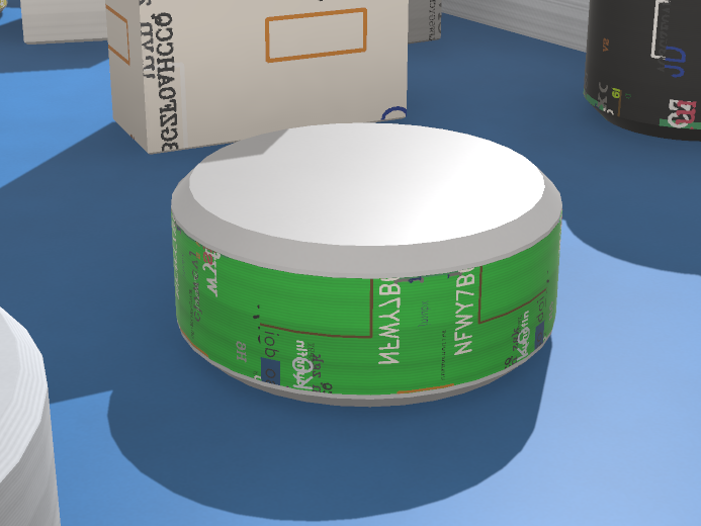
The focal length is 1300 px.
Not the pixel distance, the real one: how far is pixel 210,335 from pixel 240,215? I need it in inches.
~1 inch.
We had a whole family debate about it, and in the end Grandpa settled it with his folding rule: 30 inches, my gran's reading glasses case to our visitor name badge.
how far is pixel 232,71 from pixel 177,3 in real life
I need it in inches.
~1.1 inches.
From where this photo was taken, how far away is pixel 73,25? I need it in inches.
~20.7 inches.
